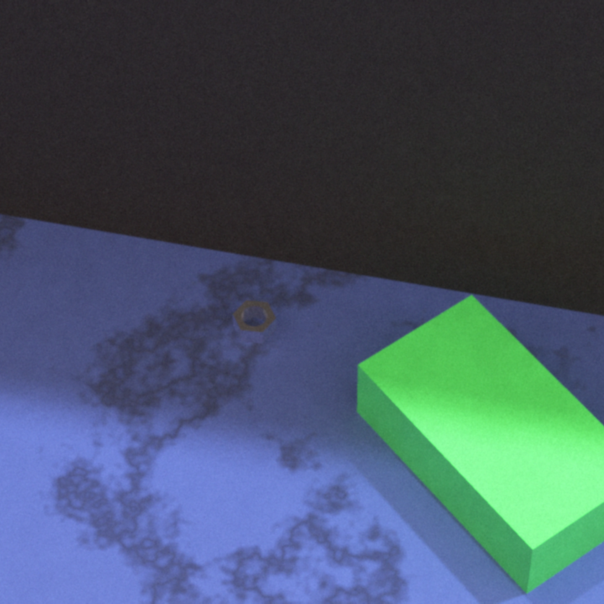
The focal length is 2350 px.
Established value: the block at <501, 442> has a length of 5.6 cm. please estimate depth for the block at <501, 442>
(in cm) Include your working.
Physical size ≈ 5.6 cm (from the question)
Endpoints: (405, 336), (598, 544)
Apparent size = √((598 - 405)² + (544 - 336)²) = 284 px
Distance = focal length · physical size / apparent size = 2350 · 5.6 / 284 = 46.3 cm
